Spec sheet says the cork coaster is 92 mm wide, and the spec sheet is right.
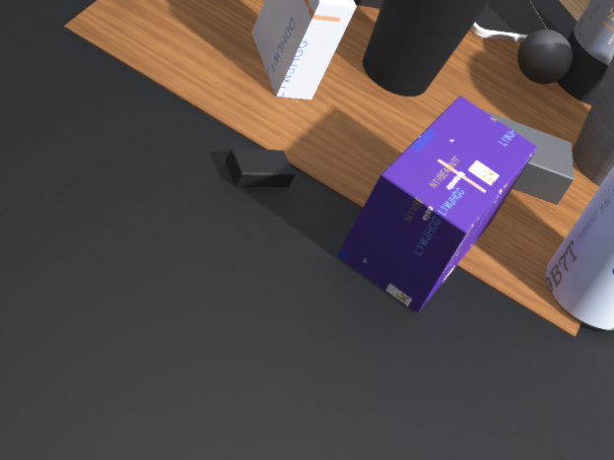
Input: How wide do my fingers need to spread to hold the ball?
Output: 41 mm.
